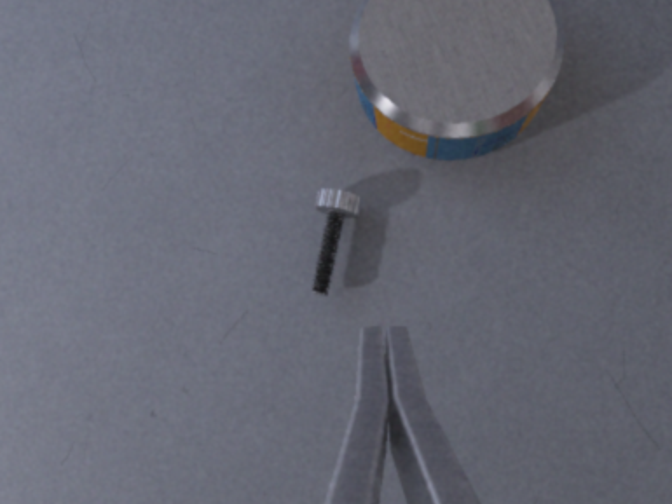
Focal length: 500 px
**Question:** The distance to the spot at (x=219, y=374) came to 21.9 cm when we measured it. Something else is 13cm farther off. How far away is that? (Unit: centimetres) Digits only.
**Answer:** 34.9

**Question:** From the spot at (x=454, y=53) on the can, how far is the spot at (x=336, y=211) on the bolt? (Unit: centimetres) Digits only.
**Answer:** 7.9

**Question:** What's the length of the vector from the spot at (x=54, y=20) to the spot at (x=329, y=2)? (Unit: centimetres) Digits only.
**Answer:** 14.6

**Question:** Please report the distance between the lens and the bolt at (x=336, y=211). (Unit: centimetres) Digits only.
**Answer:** 20.9

